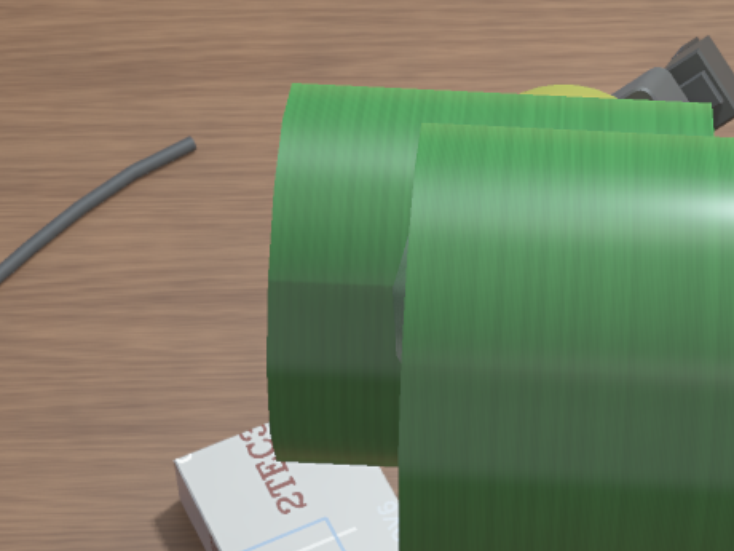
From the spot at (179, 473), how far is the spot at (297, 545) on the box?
About 60 millimetres
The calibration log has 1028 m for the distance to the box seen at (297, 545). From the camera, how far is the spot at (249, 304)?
About 1136 millimetres
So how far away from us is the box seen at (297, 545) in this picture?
About 1028 millimetres, going by the photo. Is 1028 m a typo?
